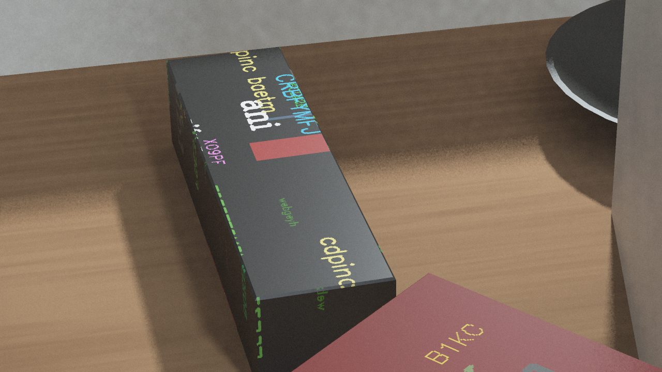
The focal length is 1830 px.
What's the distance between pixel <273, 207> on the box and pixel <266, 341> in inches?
2.3
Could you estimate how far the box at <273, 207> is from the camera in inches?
25.1
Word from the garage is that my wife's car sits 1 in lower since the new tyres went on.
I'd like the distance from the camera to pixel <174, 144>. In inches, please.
29.6
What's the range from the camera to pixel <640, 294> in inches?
24.4
